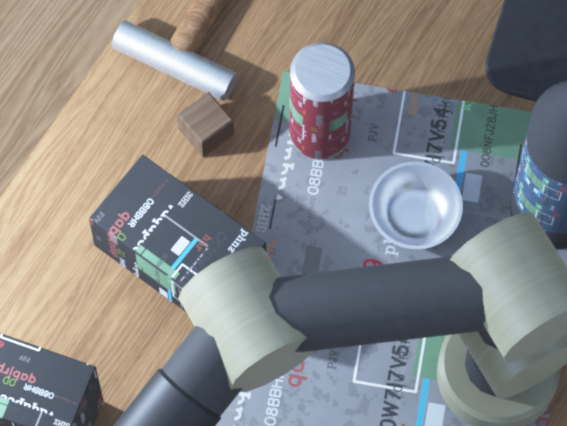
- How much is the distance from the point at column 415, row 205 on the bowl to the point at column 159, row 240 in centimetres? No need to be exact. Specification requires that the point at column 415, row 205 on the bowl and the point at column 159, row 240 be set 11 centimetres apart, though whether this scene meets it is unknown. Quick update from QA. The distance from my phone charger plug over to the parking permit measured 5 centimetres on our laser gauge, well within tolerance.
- The direct distance between the point at column 415, row 205 on the bowl and the point at column 159, row 240 works out to 23 centimetres.
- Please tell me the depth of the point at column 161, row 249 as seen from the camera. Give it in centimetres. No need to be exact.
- The distance from the camera to the point at column 161, row 249 is 202 centimetres.
